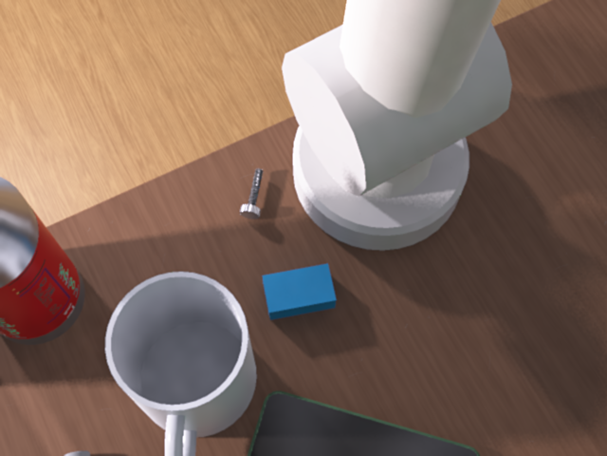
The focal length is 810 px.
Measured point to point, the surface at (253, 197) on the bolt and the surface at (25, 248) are 18 cm apart.
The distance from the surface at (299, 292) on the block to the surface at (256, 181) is 9 cm.
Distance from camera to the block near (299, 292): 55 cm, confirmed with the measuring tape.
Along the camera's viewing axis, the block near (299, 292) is 55 cm out.
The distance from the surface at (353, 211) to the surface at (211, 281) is 13 cm.
